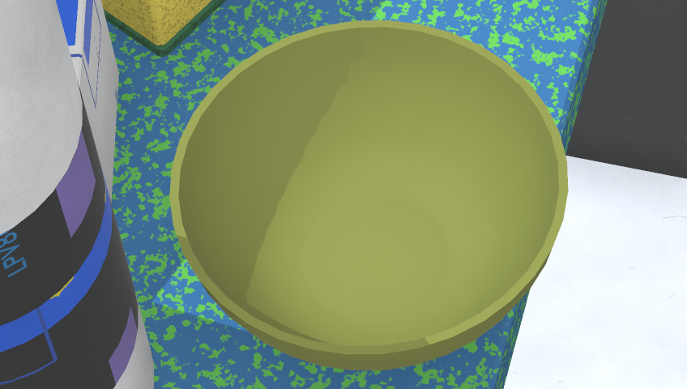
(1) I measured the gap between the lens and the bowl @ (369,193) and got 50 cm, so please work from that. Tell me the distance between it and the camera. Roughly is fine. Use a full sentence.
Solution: The z-distance from the camera to the bowl @ (369,193) is 50 cm.
